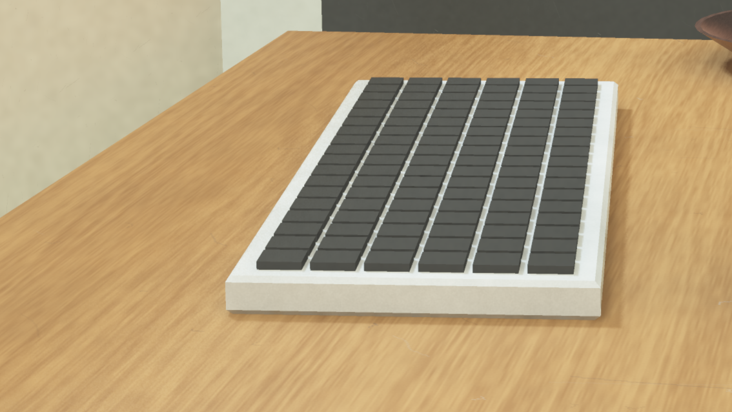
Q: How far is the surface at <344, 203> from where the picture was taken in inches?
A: 35.1
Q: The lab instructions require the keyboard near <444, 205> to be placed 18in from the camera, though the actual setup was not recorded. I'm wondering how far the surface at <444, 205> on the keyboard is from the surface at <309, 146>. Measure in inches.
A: 7.6
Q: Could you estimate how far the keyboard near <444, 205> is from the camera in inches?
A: 34.9
